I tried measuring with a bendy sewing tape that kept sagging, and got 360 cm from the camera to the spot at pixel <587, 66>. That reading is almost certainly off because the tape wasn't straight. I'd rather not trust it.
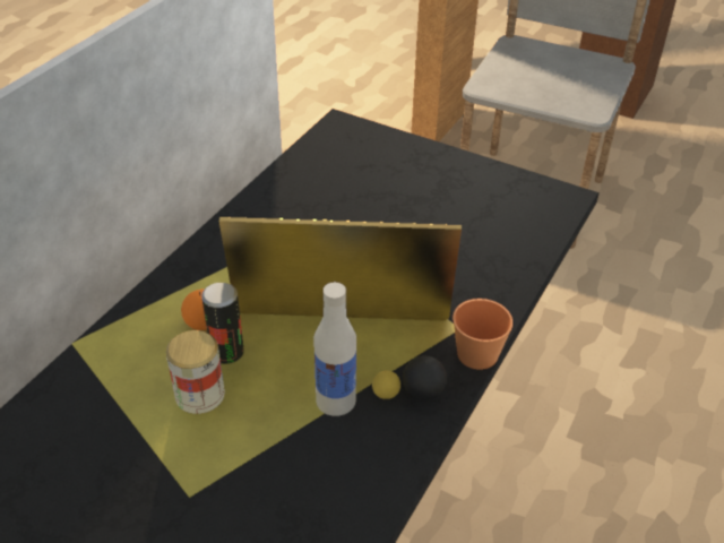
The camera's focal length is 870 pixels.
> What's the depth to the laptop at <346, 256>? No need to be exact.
The depth is 133 cm.
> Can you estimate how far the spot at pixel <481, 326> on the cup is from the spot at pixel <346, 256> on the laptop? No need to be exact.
Close to 25 cm.
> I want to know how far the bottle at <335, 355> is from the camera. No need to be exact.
The bottle at <335, 355> sits about 121 cm away.
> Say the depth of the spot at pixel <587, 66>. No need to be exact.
Estimated at 268 cm.
